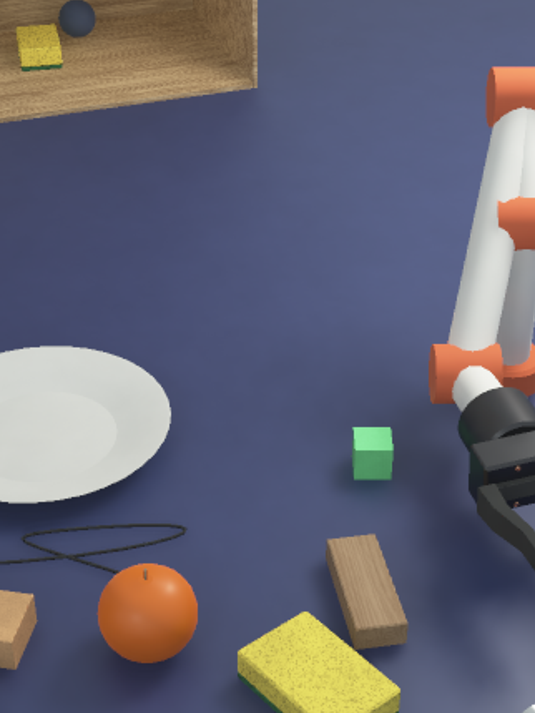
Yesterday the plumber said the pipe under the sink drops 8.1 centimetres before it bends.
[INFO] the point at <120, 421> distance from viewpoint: 138 centimetres
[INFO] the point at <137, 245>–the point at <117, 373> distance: 29 centimetres
